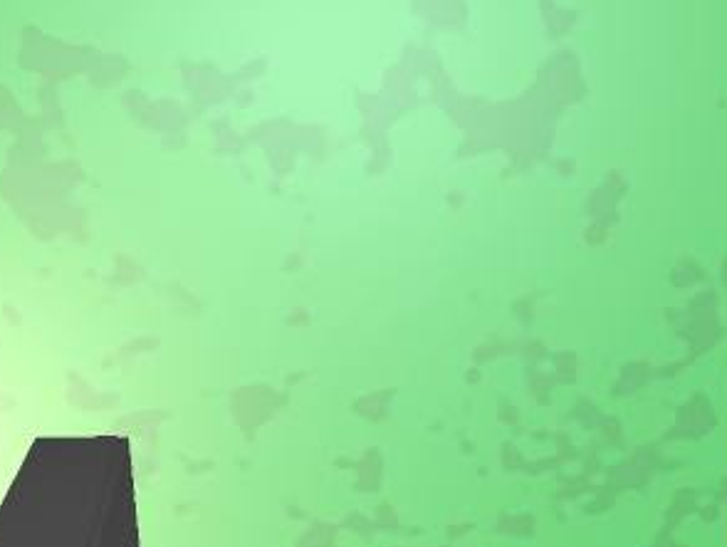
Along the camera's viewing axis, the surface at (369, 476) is 5 inches out.
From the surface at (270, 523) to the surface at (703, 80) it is 3 inches.
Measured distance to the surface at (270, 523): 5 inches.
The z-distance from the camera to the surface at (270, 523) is 5 inches.
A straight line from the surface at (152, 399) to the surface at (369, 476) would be 1 inch long.
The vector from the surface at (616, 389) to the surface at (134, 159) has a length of 2 inches.
